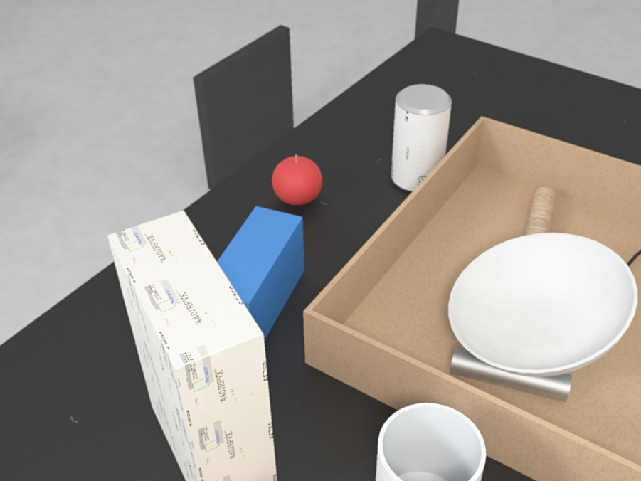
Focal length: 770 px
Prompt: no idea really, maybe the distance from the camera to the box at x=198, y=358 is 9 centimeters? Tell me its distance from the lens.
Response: 49 centimeters.

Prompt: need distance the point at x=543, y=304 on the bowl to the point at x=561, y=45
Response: 270 centimeters.

